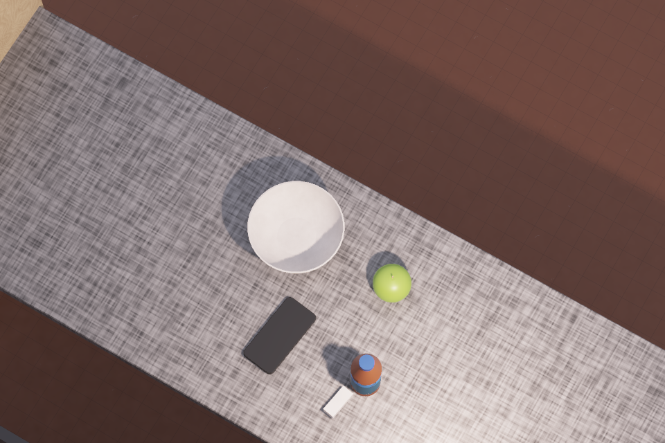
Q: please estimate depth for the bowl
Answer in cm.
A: 432 cm
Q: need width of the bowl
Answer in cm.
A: 19 cm
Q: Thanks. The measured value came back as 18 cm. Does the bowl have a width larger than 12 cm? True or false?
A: True
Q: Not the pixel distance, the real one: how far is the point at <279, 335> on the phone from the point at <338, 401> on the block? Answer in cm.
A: 17 cm
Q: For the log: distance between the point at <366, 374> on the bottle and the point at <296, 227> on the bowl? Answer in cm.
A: 36 cm
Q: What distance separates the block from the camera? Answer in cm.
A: 387 cm
